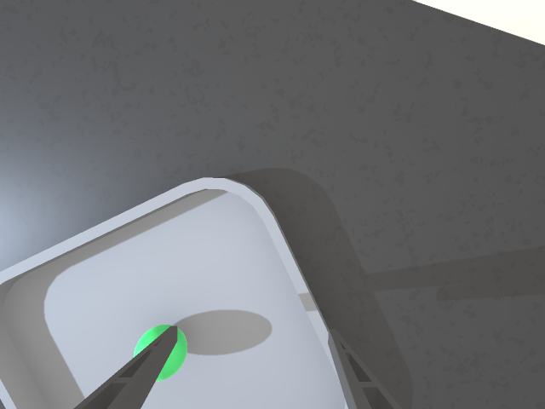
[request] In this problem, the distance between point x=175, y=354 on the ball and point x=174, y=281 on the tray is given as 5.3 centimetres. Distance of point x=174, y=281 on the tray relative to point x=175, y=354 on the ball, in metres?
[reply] 0.053 metres.
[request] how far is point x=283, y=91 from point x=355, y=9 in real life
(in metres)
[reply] 0.081 metres.
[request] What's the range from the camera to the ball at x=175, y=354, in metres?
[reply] 0.192 metres.
